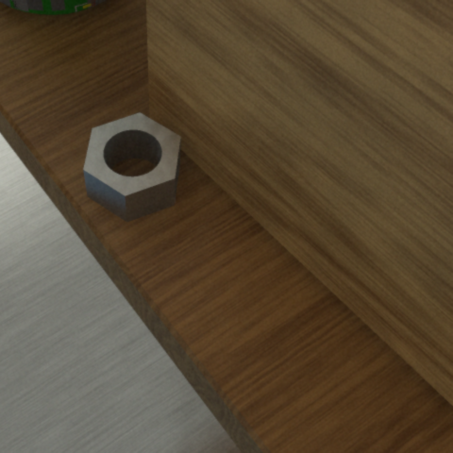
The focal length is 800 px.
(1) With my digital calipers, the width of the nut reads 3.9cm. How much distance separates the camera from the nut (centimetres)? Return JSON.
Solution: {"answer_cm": 35}
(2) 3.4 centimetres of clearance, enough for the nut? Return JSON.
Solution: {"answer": false}
